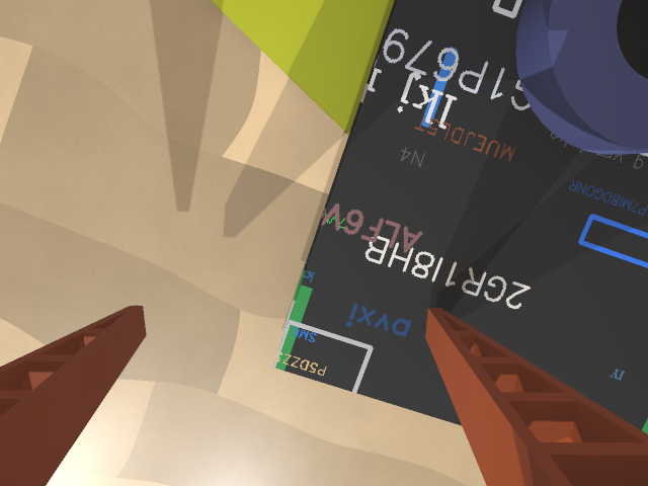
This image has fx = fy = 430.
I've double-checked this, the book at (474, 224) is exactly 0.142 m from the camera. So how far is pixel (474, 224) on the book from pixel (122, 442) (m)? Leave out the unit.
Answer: 0.17
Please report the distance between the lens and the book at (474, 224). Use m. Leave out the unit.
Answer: 0.142
